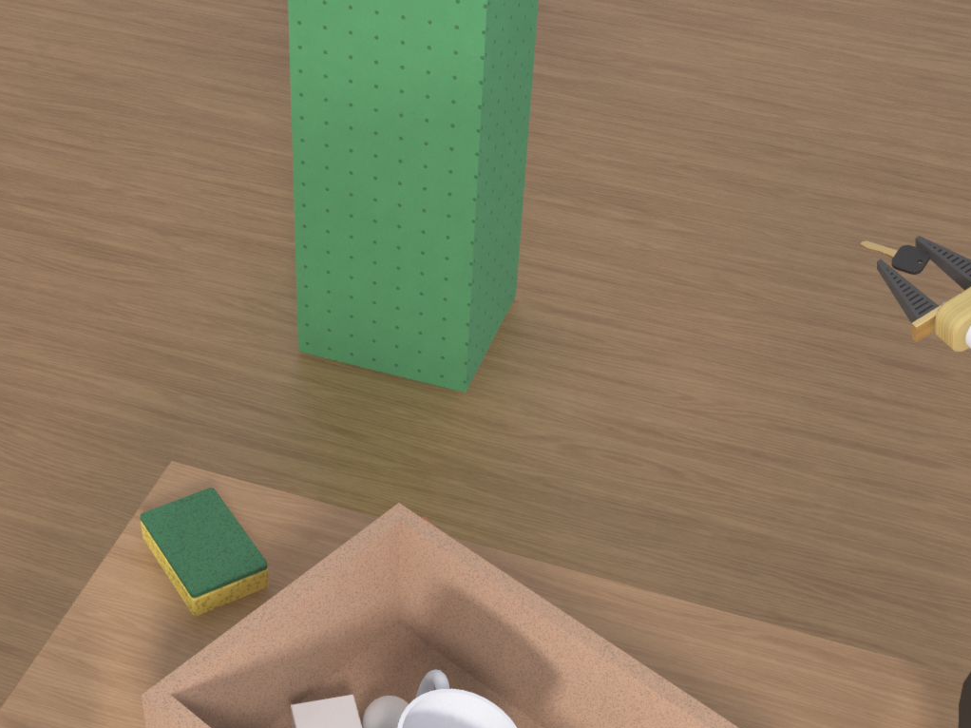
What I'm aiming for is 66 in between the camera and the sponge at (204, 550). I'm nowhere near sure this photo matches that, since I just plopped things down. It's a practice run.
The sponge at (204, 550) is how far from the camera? Approx. 54.1 in.
